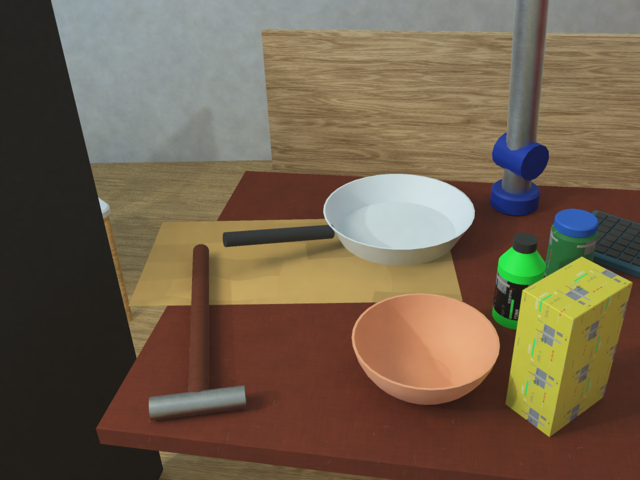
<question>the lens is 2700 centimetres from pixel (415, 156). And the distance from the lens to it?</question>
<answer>2700 centimetres can't be right. It looks like about 151.7 centimetres.</answer>
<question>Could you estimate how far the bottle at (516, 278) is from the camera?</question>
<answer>Around 87.7 centimetres.</answer>
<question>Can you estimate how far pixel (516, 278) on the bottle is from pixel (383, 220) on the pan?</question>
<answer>Around 32.5 centimetres.</answer>
